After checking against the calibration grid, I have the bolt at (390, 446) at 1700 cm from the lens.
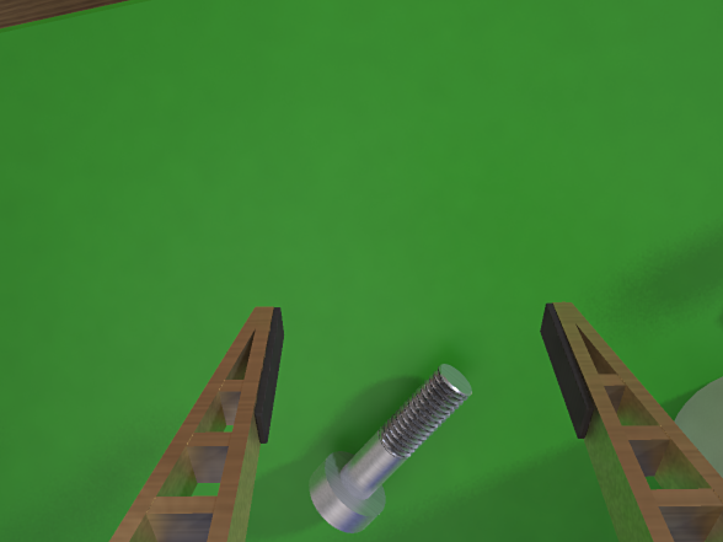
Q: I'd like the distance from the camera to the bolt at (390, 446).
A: It looks closer to 22.9 cm, so I'd double-check that 1700 cm.
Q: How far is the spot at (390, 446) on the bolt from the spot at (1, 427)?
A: 19.9 cm
